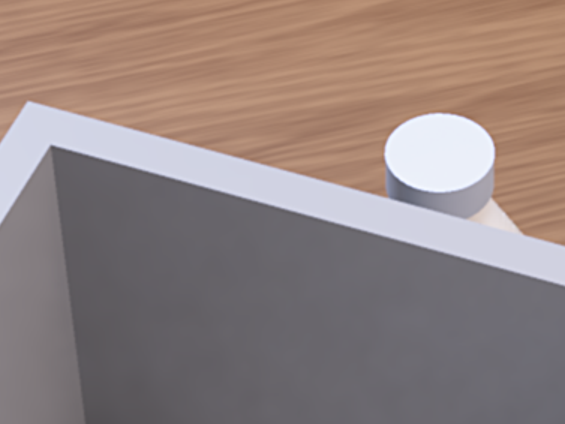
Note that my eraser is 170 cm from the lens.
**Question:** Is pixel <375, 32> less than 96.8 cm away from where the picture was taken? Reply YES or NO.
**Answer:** NO

